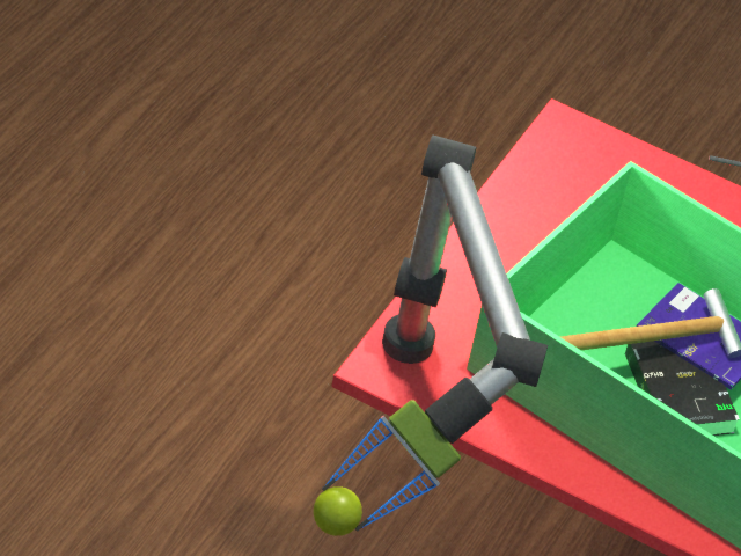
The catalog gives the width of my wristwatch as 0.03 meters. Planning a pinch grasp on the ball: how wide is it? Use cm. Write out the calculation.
Distance from the camera ≈ 329.4 cm
Edge pixels: (314, 511), (361, 511)
Span in the image = 361 − 314 = 47 px
Focal length ≈ 2430 px
Physical span = distance from the camera × span in the image ÷ focal length = 329.4 × 47 ÷ 2430 = 6.4 cm
